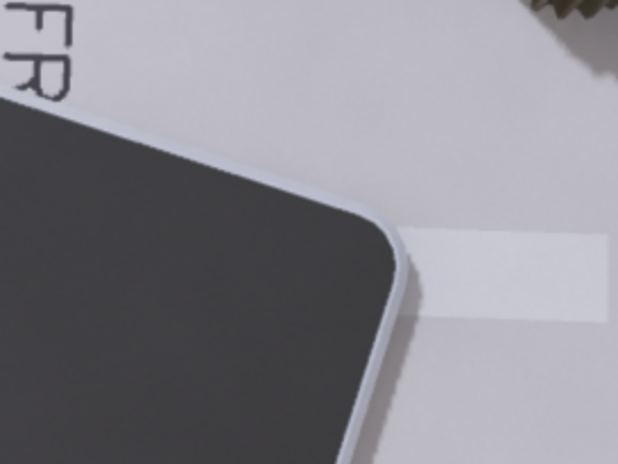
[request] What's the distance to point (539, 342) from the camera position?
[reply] 0.273 metres.
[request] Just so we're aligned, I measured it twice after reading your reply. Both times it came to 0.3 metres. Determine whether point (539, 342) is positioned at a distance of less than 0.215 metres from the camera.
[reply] No.
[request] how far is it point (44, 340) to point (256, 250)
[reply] 0.037 metres.
